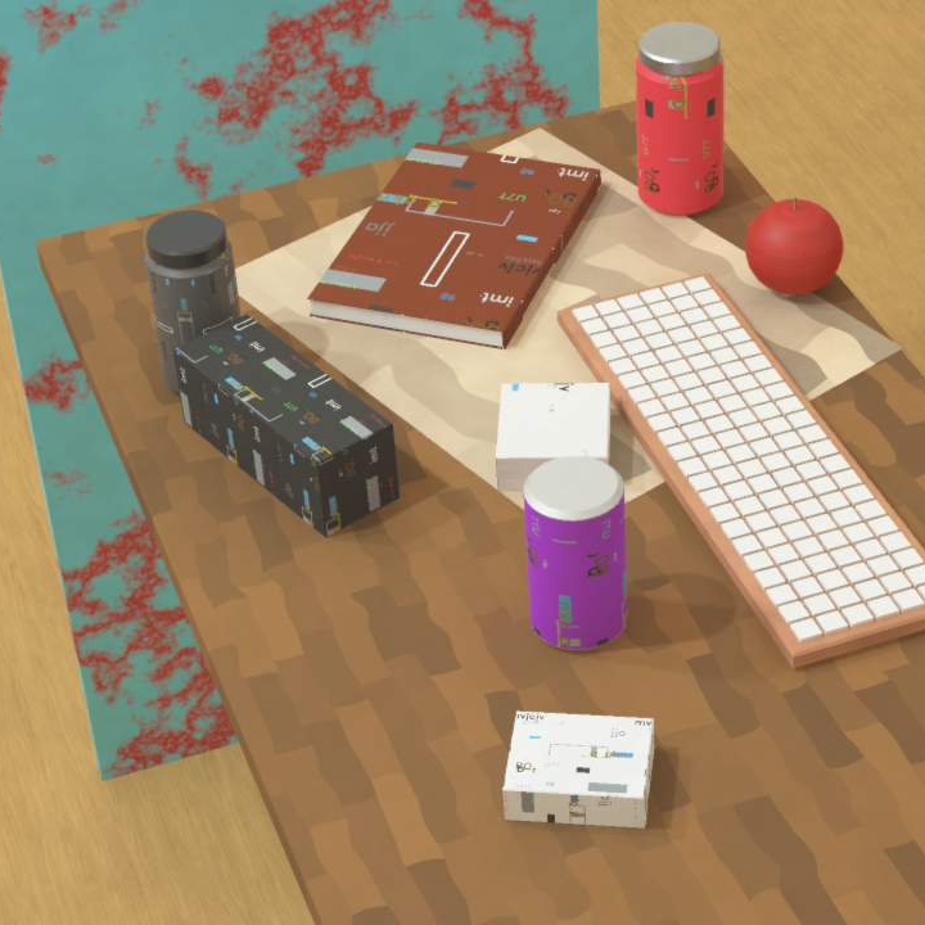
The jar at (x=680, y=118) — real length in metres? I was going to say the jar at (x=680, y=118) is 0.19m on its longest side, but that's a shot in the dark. Roughly 0.16m.
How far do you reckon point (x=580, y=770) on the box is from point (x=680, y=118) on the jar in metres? Somewhere around 0.67m.
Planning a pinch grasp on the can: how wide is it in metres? 0.06m or so.
